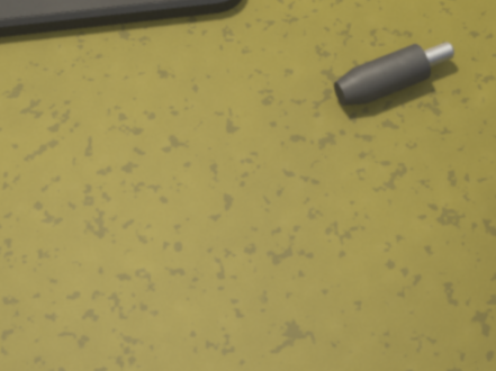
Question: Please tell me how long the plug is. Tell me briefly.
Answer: Roughly 4 centimetres at its longest.

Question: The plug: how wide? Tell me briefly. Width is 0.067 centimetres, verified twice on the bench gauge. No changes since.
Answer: Roughly 1.2 centimetres. The 0.067 centimetres figure must have the wrong number or unit.

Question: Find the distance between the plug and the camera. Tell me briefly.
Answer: Roughly 31.3 centimetres.

